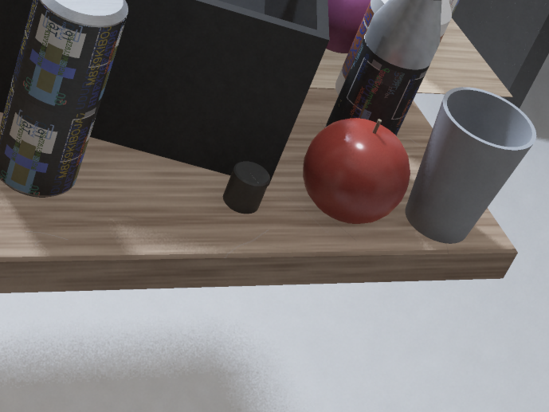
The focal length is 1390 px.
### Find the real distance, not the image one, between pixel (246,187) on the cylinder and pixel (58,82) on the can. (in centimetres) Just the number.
15.4

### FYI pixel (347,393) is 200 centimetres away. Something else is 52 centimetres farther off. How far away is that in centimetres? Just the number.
252

